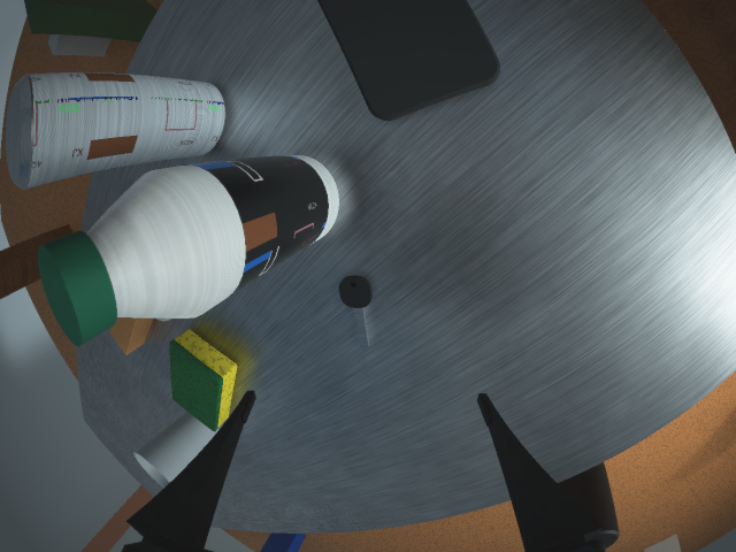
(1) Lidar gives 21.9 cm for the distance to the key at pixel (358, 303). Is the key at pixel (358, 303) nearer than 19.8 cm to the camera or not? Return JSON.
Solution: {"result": false}
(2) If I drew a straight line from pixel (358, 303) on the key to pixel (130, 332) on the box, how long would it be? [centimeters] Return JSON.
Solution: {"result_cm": 28.3}
